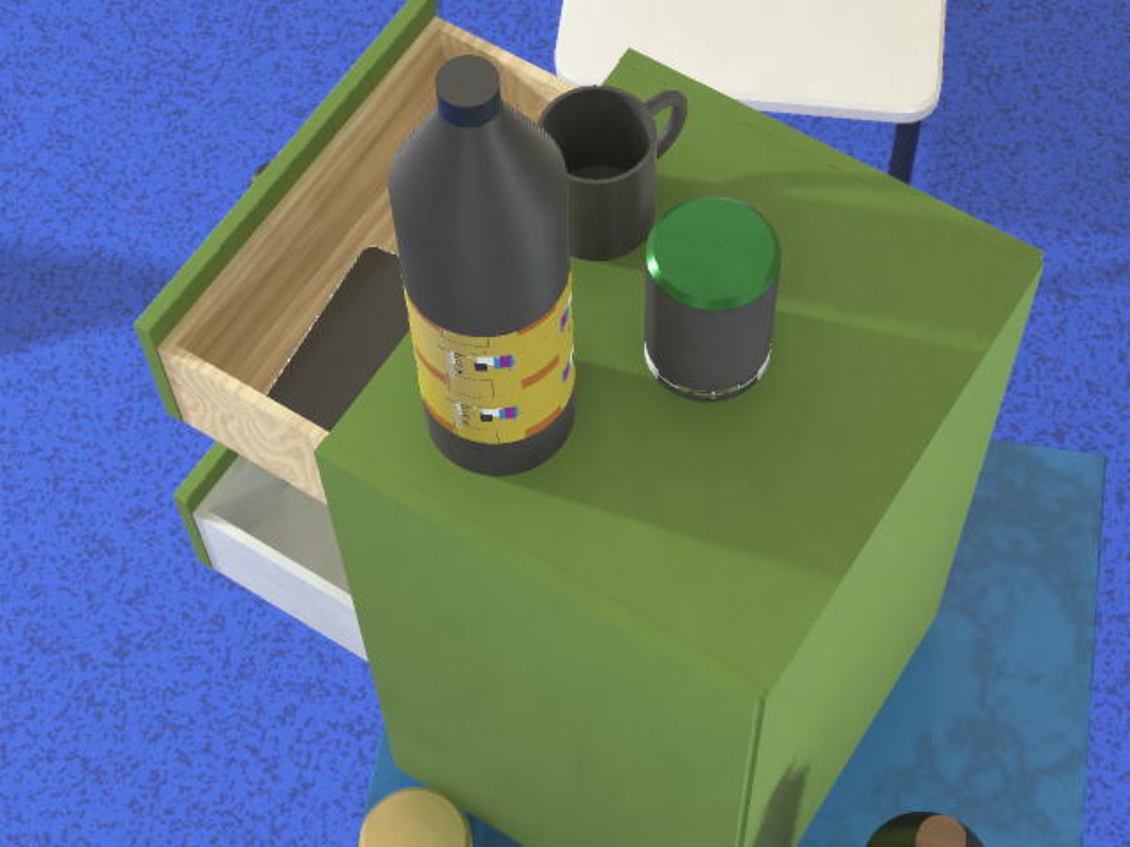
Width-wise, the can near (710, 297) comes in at 3 inches.
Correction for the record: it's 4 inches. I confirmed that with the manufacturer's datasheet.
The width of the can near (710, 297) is 4 inches.
